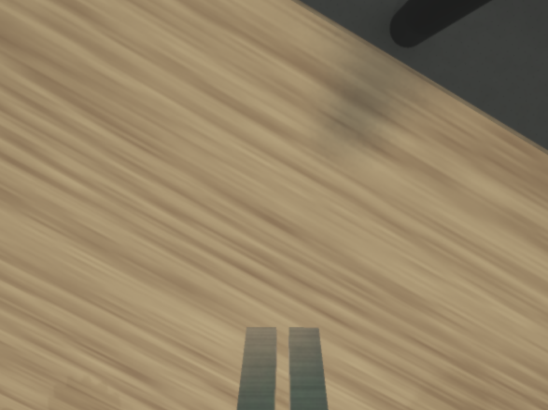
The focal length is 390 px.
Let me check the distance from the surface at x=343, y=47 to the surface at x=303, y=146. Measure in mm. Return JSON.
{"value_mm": 43}

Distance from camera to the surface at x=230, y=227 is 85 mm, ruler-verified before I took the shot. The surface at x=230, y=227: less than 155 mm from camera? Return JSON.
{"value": true}

